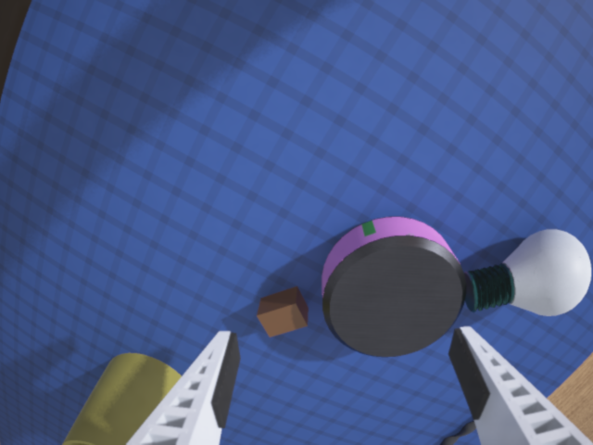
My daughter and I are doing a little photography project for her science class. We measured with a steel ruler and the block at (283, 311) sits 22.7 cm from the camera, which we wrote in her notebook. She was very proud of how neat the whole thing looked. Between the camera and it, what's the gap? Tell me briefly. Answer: 22.7 cm from the camera.
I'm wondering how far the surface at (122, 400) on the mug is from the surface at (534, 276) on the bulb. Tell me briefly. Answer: I get 28.1 cm.
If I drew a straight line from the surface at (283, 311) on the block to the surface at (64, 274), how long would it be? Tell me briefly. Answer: I get 17.4 cm.
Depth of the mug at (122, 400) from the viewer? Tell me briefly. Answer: It's 23.1 cm away.
